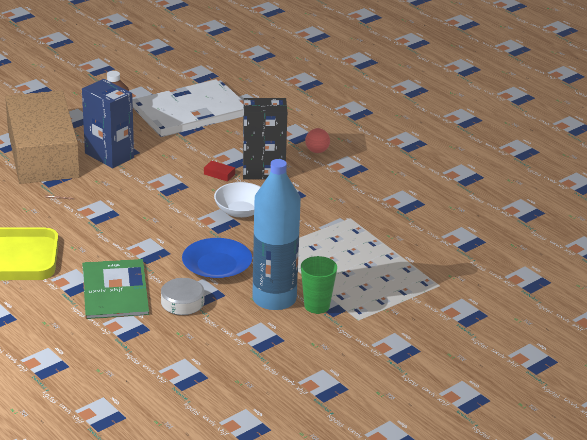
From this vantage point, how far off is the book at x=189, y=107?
3.7 meters
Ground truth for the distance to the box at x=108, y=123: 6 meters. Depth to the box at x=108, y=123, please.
6 meters
